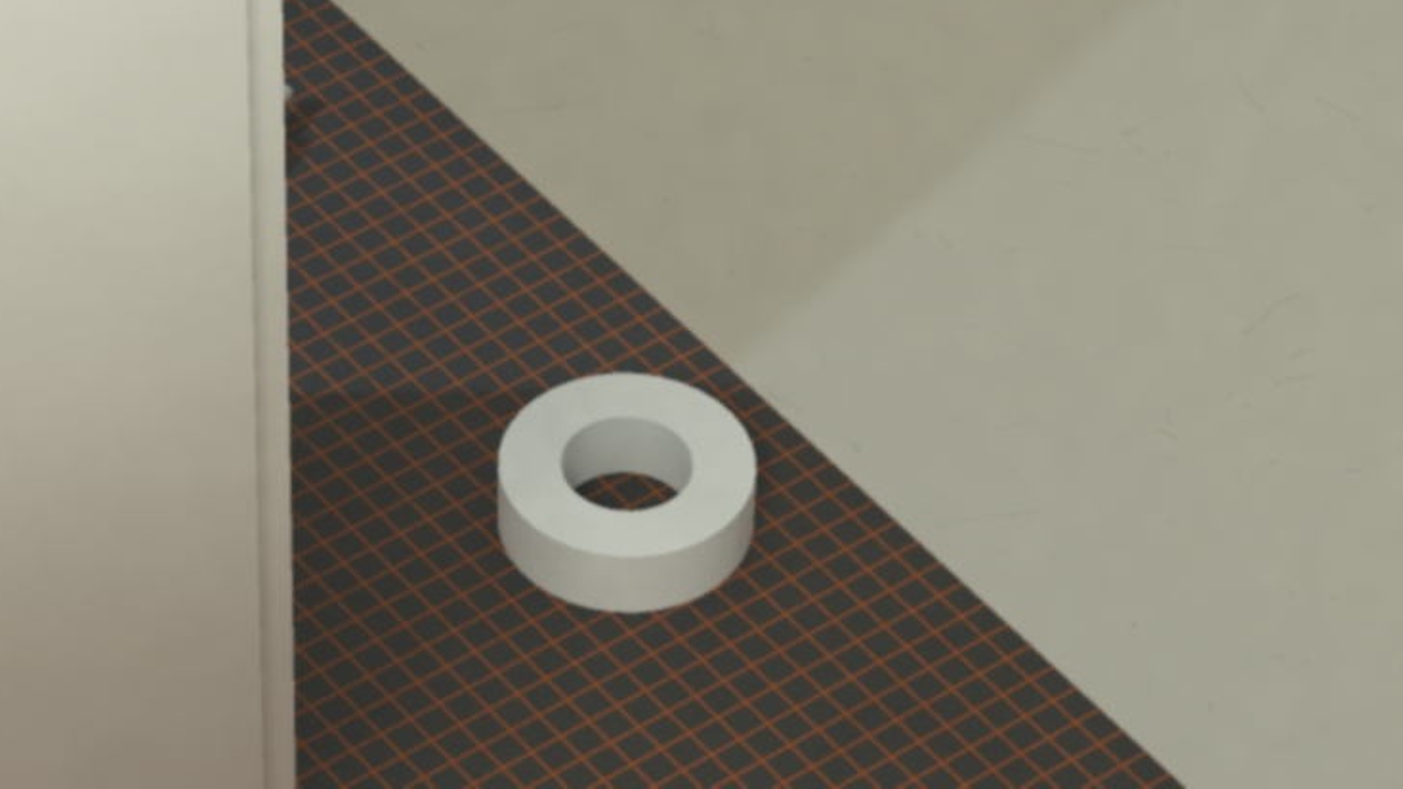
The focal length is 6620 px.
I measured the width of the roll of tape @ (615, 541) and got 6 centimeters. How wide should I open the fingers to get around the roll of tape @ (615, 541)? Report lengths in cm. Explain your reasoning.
Actual span ≈ 6.0 cm (as stated)
So the width is 6.0 cm.
